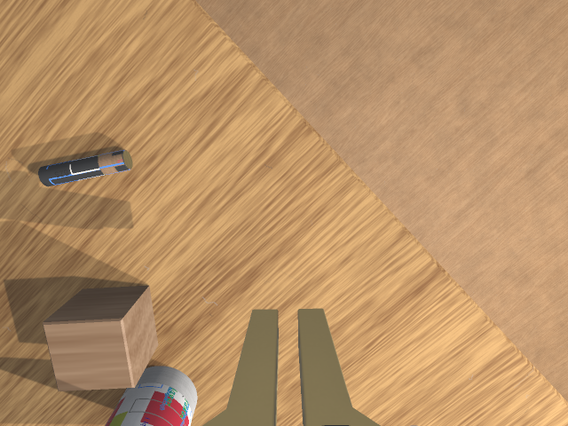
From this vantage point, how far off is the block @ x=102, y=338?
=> That's 174 mm.
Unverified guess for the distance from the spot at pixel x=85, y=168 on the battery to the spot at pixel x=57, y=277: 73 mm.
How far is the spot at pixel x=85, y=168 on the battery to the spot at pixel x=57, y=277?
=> It comes to 70 mm.
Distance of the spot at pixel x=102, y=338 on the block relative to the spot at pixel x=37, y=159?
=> approx 98 mm
